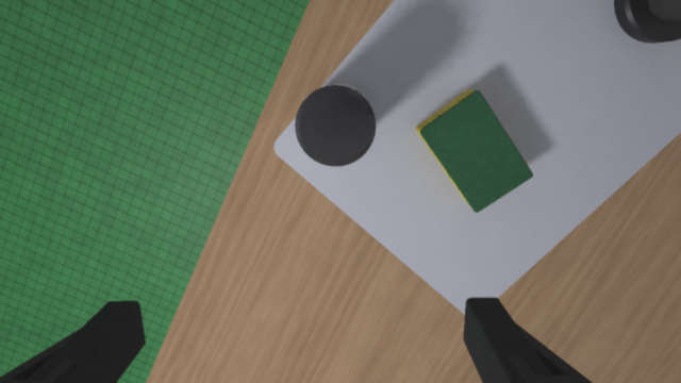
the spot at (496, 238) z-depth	0.493 m
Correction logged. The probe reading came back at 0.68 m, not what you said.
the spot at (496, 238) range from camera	0.68 m
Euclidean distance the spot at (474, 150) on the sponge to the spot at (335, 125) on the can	0.224 m
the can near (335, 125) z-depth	0.474 m
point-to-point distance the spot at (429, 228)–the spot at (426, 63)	0.251 m
